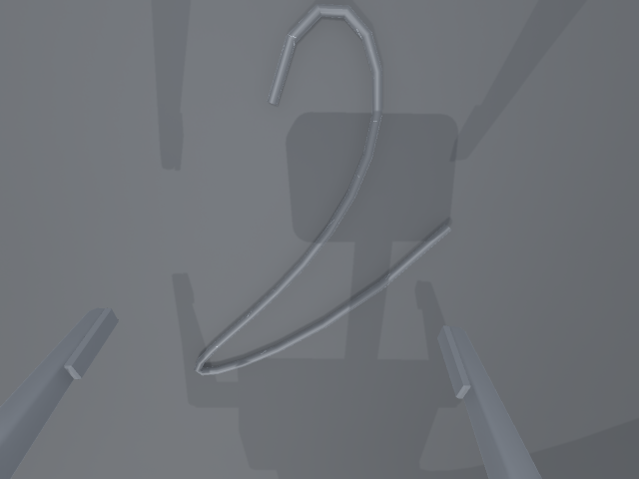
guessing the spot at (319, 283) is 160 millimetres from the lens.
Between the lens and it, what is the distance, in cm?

14 cm

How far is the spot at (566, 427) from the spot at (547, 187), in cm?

15.9 cm

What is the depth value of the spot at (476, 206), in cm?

13.1 cm

